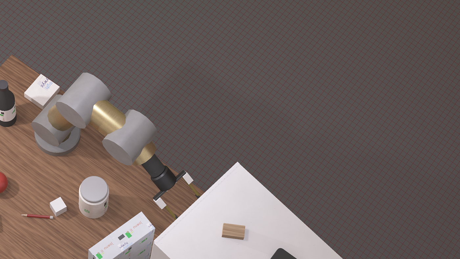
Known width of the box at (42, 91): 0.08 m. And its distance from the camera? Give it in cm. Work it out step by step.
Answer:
Physical size = 8.0 cm (from the question)
Opposite edges: (32, 83), (51, 100)
Size in pixels = √((51 − 32)² + (100 − 83)²) = 25 px
Focal length ≈ 1200 px
Distance = focal length × physical size ÷ size in pixels = 1200 × 8.0 ÷ 25 = 384.0 cm
